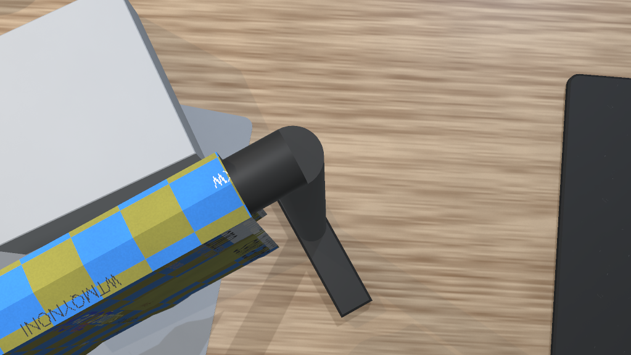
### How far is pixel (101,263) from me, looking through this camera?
41 cm

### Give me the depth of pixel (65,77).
81.6 cm

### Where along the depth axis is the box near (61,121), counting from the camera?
81.2 cm

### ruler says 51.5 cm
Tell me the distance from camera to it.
51.5 cm

